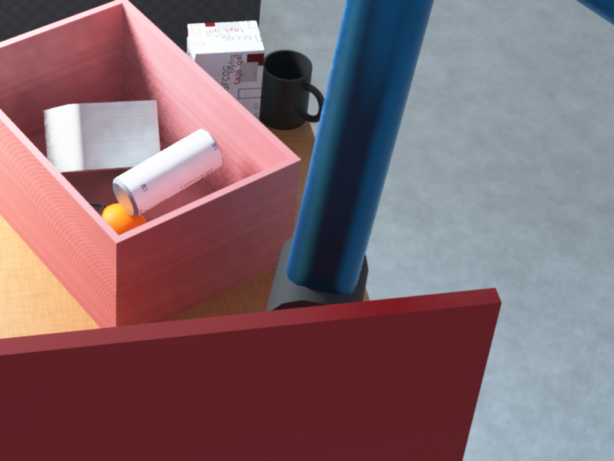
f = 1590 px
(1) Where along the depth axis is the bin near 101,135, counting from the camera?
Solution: About 1.96m
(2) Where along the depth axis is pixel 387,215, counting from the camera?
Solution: About 3.4m
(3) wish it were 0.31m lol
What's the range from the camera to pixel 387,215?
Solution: About 3.4m
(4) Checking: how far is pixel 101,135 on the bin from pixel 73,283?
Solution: About 0.19m
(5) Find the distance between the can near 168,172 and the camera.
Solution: About 1.92m
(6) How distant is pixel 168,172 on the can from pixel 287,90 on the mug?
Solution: About 0.29m
